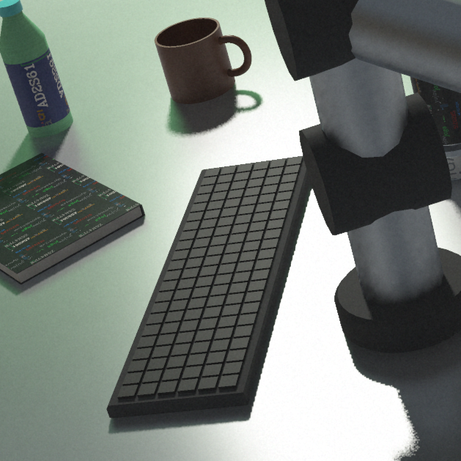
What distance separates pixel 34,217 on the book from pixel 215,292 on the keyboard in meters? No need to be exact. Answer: 0.3
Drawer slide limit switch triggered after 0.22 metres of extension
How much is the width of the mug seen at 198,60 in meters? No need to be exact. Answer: 0.1
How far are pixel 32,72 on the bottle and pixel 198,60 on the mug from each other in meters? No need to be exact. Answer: 0.2
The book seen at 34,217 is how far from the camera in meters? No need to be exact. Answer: 1.8
